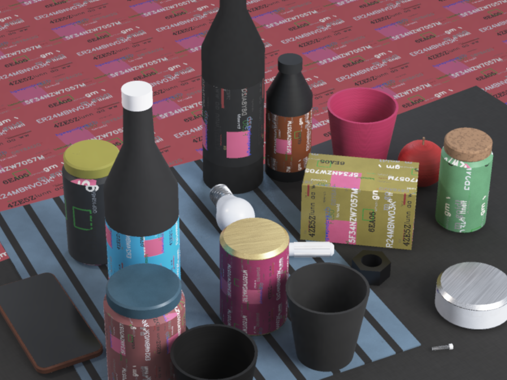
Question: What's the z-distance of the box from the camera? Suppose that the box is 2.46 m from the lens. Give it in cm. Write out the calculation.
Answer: Distance from the camera = 246.0 cm, as given
No estimate is needed, so the answer is 246.0 cm.
